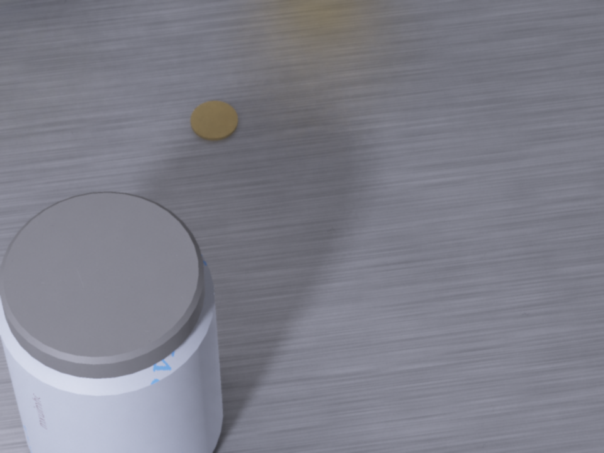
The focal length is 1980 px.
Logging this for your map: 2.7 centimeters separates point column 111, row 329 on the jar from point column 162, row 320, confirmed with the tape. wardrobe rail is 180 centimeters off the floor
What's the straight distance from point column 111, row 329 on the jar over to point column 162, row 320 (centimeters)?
2.7 centimeters

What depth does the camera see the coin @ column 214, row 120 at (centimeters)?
131.4 centimeters

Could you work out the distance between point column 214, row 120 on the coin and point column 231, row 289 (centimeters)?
13.2 centimeters

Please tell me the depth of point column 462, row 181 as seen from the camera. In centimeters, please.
129 centimeters

